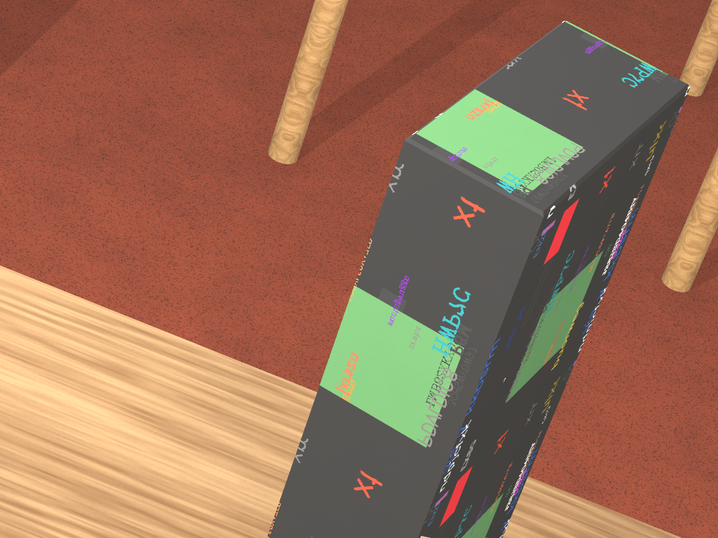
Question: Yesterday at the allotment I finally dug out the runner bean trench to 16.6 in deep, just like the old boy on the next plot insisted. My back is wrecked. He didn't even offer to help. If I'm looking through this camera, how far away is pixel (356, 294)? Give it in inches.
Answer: Roughly 24.3 in.

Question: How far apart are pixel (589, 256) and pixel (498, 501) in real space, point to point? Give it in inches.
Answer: That's roughly 3.7 in.

